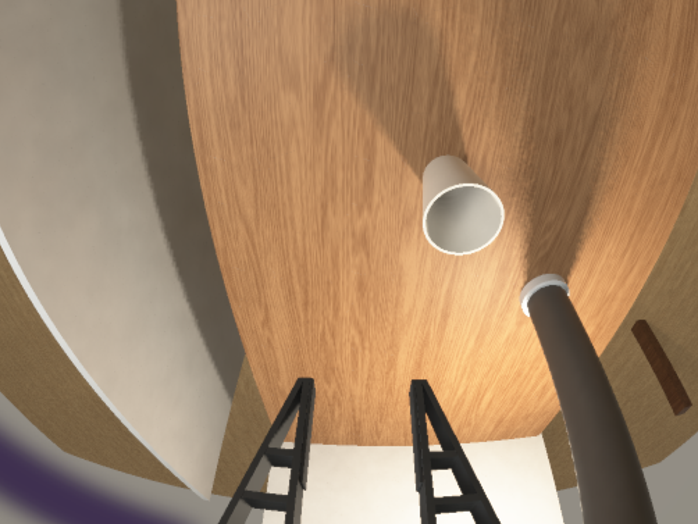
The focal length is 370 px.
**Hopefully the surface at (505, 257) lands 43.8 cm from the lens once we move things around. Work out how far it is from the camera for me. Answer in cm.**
54.2 cm

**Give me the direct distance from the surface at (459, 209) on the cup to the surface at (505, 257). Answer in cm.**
14.6 cm

